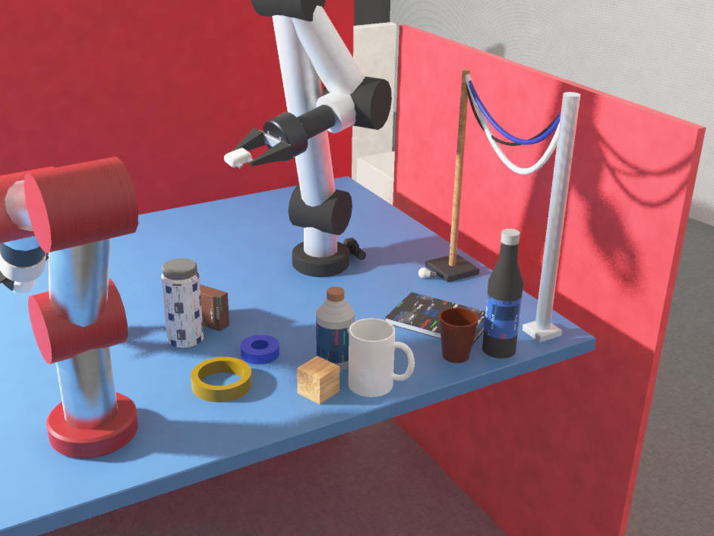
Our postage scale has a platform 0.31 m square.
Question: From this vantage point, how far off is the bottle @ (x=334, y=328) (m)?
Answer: 1.48 m

